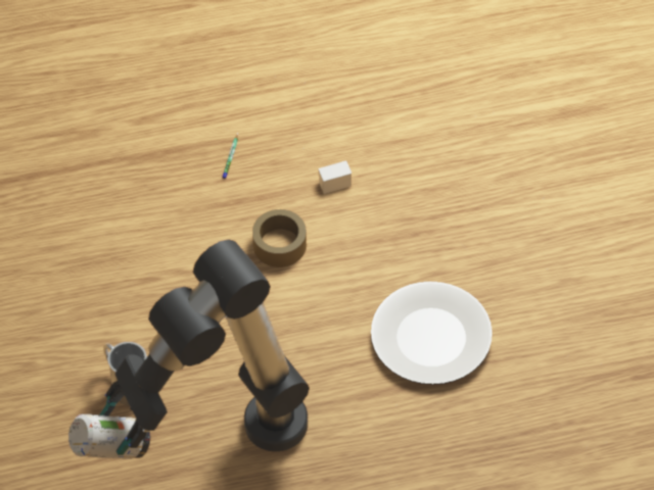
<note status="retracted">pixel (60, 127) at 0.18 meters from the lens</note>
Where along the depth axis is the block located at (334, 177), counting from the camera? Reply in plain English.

In camera coordinates, the block located at (334, 177) has a depth of 4.45 meters.

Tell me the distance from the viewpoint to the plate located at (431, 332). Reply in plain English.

The depth at the plate located at (431, 332) is 4.29 meters.

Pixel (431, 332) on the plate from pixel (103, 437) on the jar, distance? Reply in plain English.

Pixel (431, 332) on the plate and pixel (103, 437) on the jar are 0.77 meters apart.

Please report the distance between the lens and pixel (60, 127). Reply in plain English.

Along the camera's viewing axis, pixel (60, 127) is 4.59 meters out.

